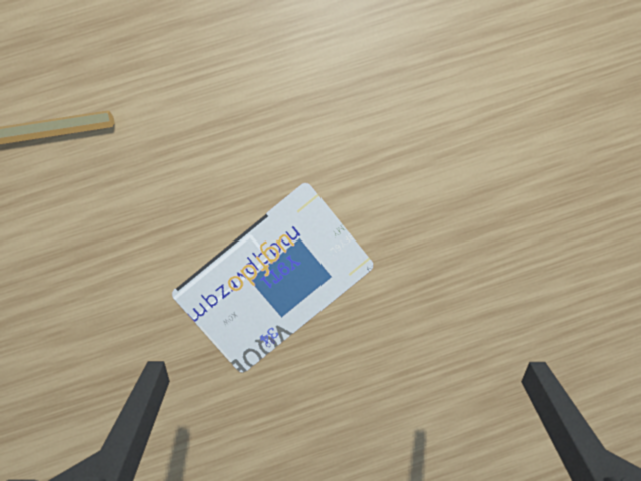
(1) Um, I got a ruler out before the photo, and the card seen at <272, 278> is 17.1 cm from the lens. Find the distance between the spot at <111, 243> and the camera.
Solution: around 16.6 cm
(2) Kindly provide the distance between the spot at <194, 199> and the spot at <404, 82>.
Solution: around 9.8 cm
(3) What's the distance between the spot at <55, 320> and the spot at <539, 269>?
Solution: around 20.4 cm
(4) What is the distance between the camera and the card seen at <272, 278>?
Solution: 17.1 cm
